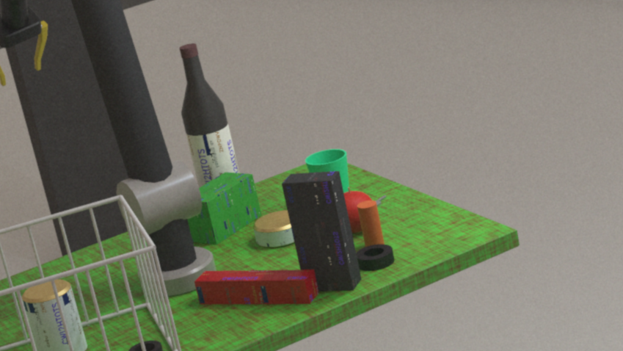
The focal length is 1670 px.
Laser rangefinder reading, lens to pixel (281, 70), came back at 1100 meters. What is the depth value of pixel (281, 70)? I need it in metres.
That 1100 meters doesn't fit this picture. I'd estimate 6.04 meters.
